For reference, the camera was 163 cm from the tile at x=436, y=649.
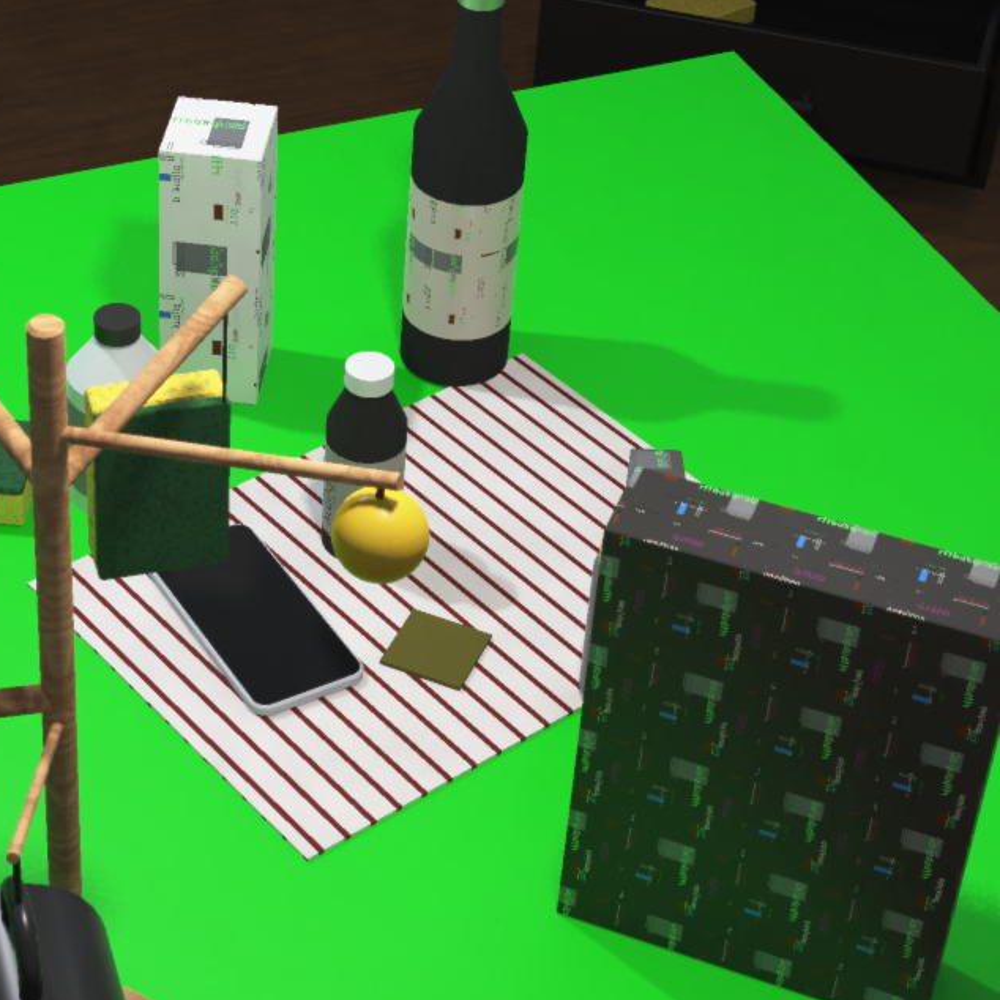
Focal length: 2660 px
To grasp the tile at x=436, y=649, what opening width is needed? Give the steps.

Depth = 163.0 cm (given)
Endpoints: (396, 636), (475, 662)
Apparent span = sqrt((475 - 396)^2 + (662 - 636)^2) = 83 px
True span = depth * apparent span / focal length = 163.0 * 83 / 2660 = 5.1 cm
